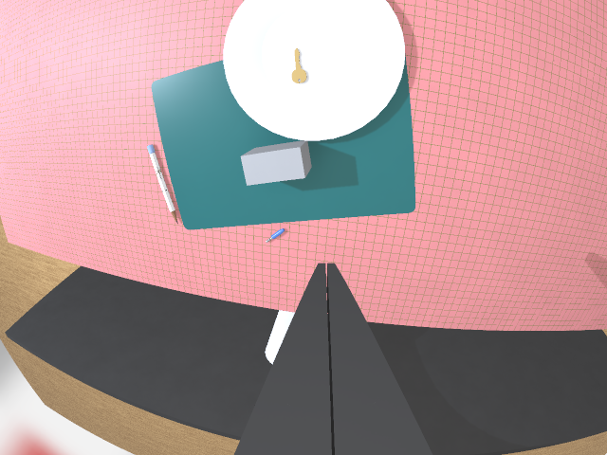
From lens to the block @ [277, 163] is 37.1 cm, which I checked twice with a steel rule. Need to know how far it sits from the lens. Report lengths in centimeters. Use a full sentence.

The camera depth at the block @ [277, 163] is 37.1 cm.

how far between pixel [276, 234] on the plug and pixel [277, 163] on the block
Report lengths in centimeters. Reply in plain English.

Straight-line distance, pixel [276, 234] on the plug to pixel [277, 163] on the block: 13.2 cm.

